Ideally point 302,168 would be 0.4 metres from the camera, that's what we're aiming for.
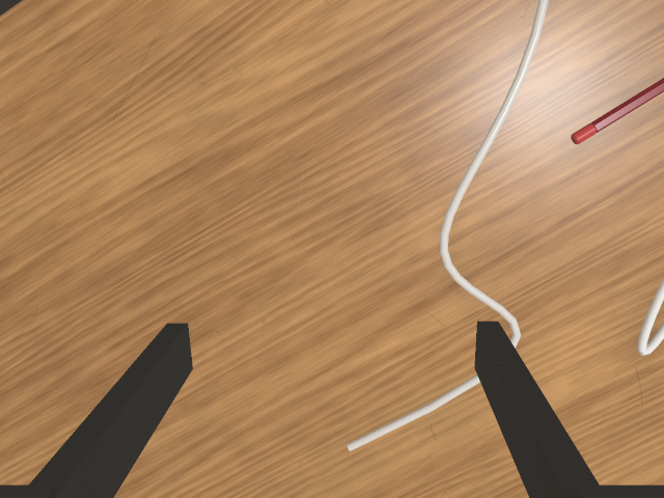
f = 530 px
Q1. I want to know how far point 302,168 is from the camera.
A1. approx. 0.34 metres

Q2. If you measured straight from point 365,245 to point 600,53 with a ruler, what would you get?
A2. approx. 0.19 metres

